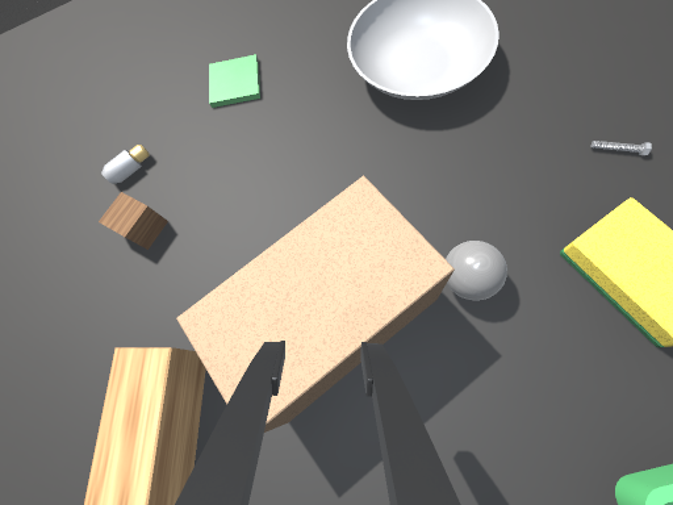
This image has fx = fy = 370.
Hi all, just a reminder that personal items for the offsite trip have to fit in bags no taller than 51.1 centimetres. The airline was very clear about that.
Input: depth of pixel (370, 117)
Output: about 34.6 centimetres
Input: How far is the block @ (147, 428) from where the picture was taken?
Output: about 22.8 centimetres
